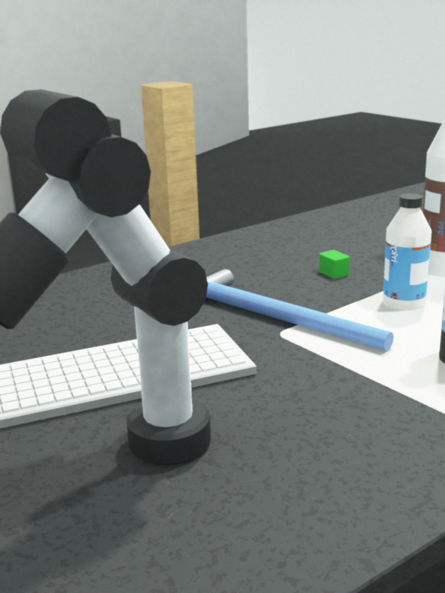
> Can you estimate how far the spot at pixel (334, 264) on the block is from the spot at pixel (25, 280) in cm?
67.4 centimetres or so.
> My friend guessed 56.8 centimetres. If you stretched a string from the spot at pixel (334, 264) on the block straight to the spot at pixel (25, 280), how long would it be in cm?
It's about 67.4 centimetres.
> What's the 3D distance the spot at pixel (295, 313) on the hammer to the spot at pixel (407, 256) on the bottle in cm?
Roughly 17.3 centimetres in a straight line.
